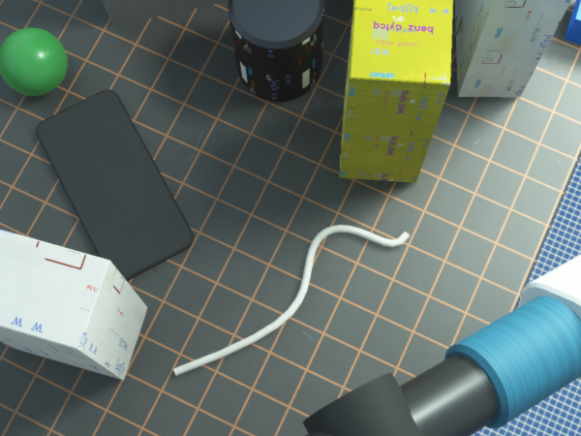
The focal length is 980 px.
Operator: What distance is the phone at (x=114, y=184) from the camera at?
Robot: 81.5 cm
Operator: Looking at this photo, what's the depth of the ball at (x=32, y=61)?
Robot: 79.7 cm
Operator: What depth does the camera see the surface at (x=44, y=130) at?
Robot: 82.9 cm
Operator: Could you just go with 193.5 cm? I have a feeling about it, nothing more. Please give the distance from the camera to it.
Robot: 82.9 cm
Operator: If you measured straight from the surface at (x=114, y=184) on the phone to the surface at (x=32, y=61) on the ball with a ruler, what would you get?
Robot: 12 cm
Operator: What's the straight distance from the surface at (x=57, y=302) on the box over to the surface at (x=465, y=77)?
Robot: 38 cm
